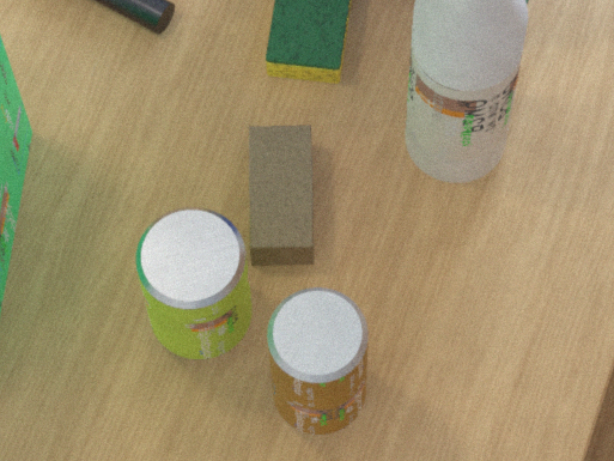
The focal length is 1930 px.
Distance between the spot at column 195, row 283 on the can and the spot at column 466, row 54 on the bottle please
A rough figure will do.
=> 0.2 metres
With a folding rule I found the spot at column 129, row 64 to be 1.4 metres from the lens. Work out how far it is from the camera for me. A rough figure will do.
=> 1.4 metres
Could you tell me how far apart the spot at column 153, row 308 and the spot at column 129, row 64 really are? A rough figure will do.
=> 0.2 metres
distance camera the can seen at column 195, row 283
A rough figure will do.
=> 1.2 metres
